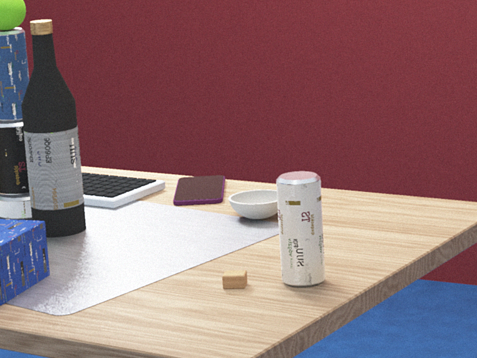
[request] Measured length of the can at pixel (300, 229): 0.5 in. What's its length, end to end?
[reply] That 0.5 in doesn't fit this picture. I'd estimate 0.5 feet.
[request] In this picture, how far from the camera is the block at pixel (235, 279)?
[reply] about 6 feet
